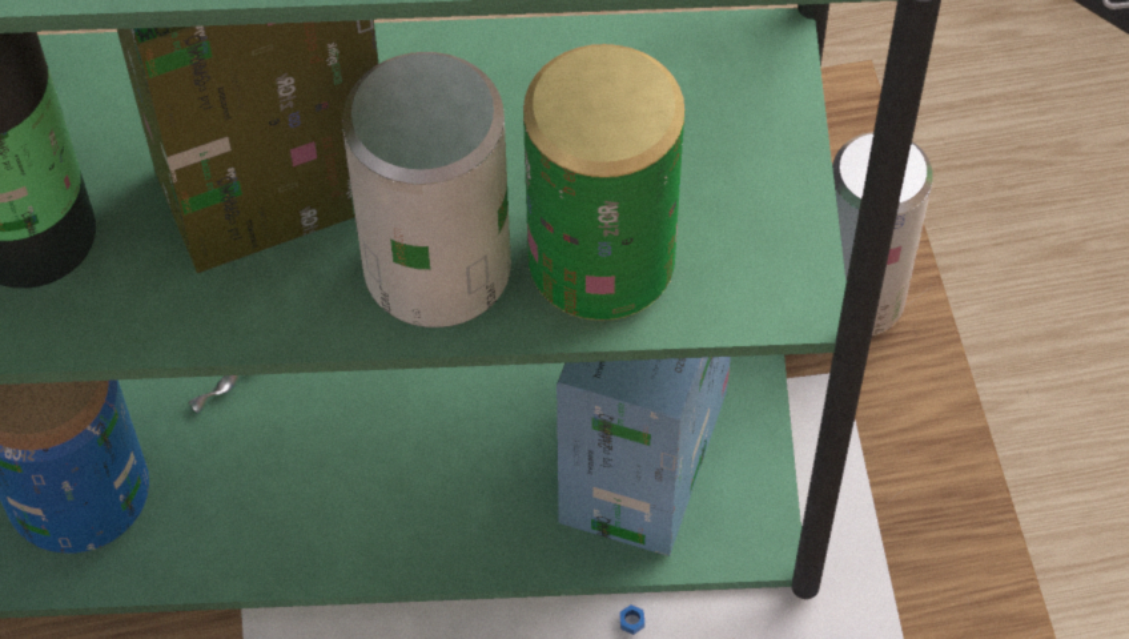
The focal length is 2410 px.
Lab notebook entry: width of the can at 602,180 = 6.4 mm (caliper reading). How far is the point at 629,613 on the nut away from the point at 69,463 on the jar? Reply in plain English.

Looks like 30.2 centimeters.

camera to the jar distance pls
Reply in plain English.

Approximately 120.3 centimeters.

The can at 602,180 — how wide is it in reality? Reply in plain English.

6.4 mm can't be right. It looks like about 6.4 centimeters.

